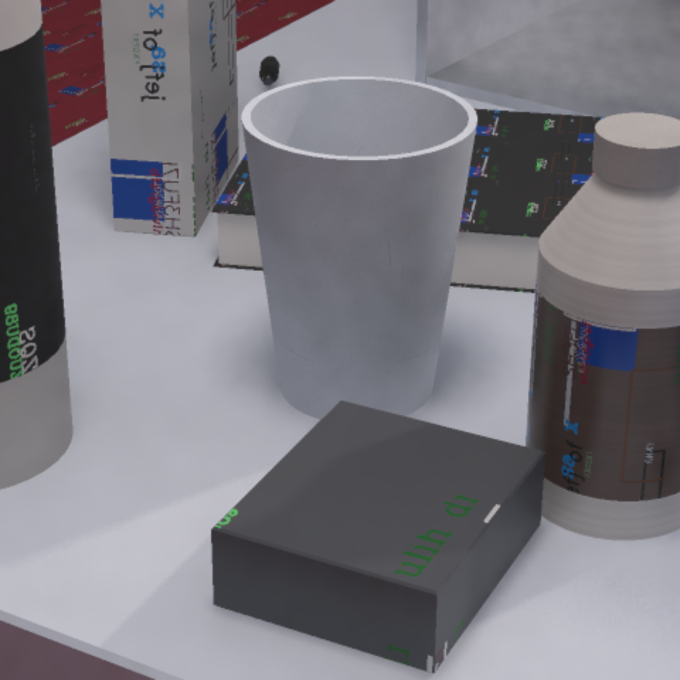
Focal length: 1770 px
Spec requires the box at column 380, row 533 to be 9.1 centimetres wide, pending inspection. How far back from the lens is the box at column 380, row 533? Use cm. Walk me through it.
Physical size: about 8.3 cm
Endpoints: (252, 489), (508, 568)
Size in the image = sqrt((508 - 252)^2 + (568 - 489)^2) = 268 px
Depth = focal length * physical size / size in the image = 1770 * 8.3 / 268 = 54.8 cm
